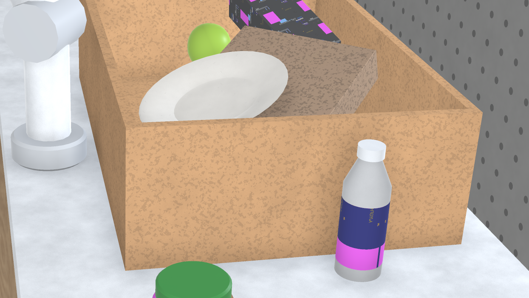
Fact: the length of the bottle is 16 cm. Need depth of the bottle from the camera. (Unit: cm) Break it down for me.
Physical size ≈ 16.0 cm (given)
Edges: (356, 281), (372, 139)
Size in the image = √((372 - 356)² + (281 - 139)²) = 143 px
Focal length ≈ 990 px
Distance from the camera = focal length · physical size / size in the image = 990 · 16.0 / 143 = 110.8 cm
